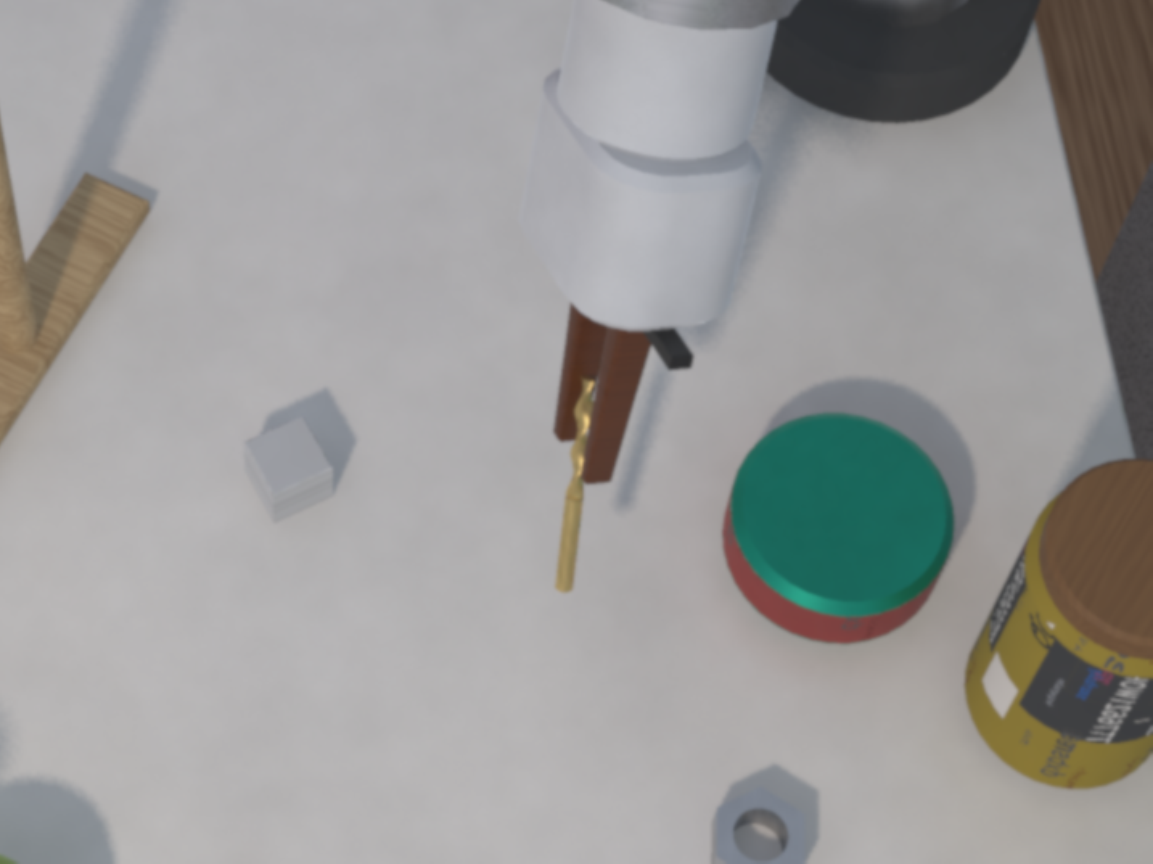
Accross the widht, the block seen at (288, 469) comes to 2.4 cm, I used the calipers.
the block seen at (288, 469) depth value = 91.7 cm
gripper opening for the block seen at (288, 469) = 2.4 cm
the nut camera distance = 87.8 cm
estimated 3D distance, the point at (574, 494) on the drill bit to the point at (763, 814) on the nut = 11.6 cm
